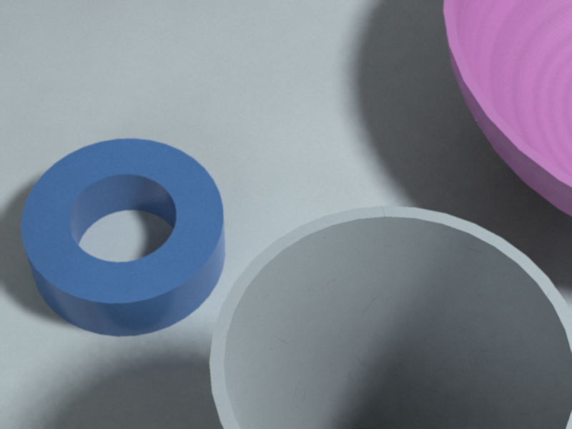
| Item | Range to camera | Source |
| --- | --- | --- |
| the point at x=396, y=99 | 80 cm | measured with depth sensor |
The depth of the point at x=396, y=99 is 80 cm.
